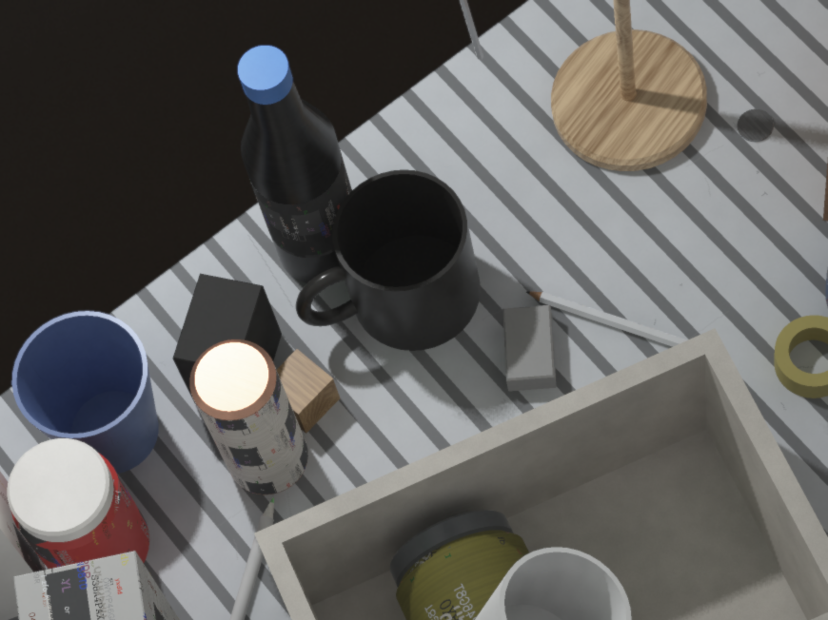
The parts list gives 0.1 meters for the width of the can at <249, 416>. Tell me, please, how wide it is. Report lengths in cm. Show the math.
Actual span ≈ 10.0 cm (from the question)
So the width is 10.0 cm.
